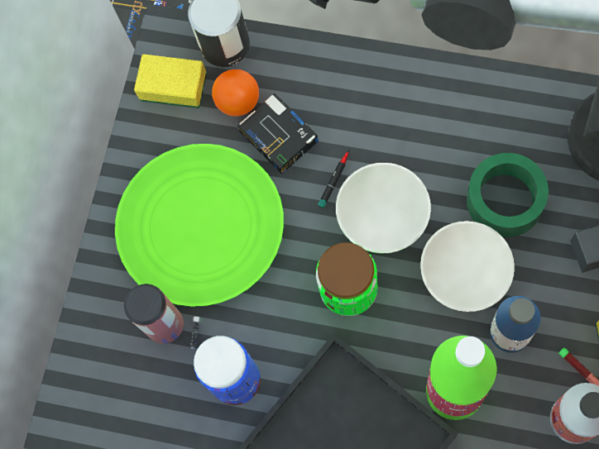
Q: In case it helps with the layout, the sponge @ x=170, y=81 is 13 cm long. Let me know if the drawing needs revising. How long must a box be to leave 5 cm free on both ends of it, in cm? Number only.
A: 23
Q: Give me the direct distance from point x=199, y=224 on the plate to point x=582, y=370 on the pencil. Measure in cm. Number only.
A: 76
